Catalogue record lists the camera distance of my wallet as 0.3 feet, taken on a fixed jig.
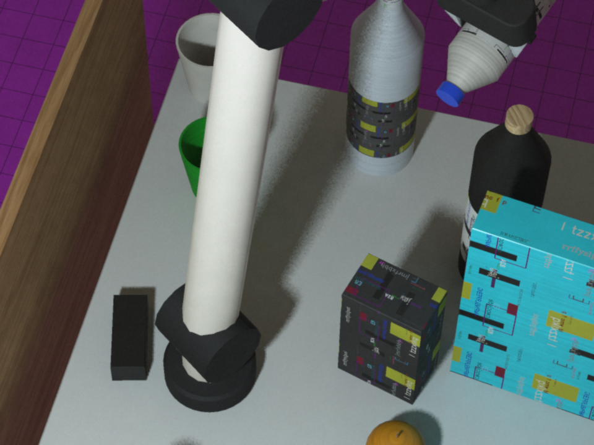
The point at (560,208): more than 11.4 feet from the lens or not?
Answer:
no
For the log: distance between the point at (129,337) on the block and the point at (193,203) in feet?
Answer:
0.7 feet
